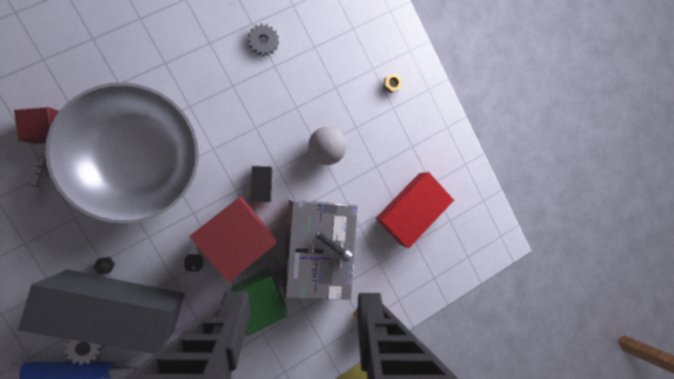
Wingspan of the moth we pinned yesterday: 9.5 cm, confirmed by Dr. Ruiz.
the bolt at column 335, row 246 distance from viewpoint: 38.6 cm.
